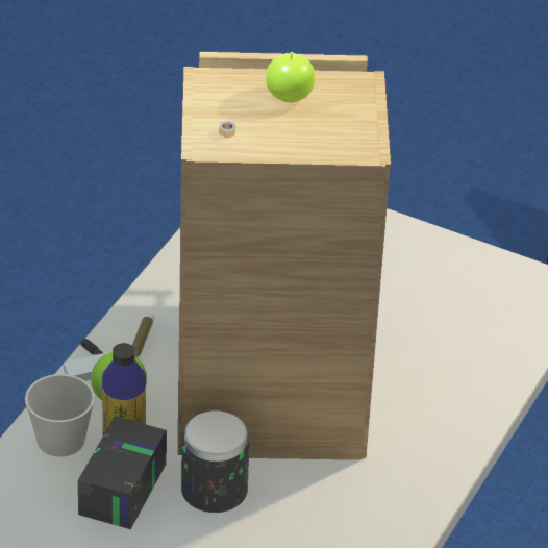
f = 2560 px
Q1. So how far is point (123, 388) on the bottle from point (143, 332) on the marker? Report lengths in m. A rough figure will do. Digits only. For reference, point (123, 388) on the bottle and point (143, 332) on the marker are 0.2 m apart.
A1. 0.2

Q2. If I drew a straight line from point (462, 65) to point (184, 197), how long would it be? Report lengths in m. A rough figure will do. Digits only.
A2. 2.2

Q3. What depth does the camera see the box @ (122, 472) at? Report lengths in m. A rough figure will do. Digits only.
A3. 2.8

